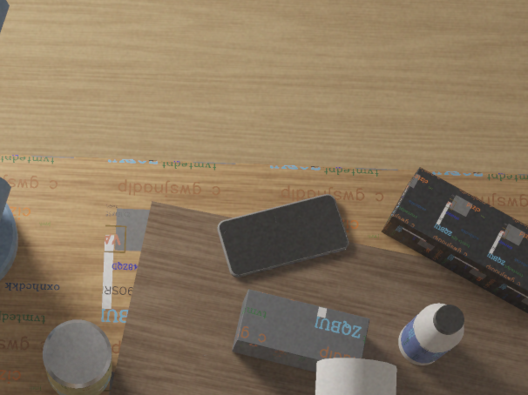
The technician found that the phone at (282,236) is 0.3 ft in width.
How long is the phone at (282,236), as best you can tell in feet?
0.6
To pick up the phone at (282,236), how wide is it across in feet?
0.3
